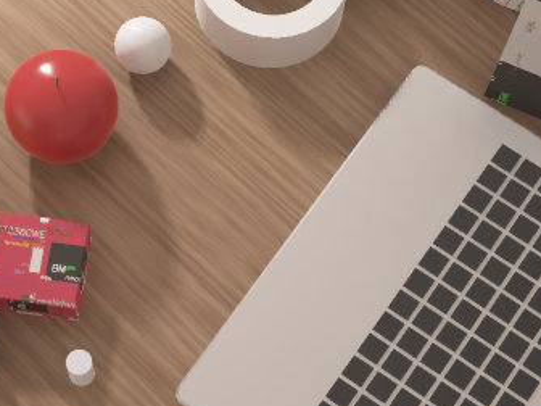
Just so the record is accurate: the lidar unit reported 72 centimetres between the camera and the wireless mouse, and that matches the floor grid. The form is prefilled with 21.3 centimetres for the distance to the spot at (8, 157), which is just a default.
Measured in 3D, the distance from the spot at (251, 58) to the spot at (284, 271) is 16.4 centimetres.
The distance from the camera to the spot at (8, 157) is 105.6 centimetres.
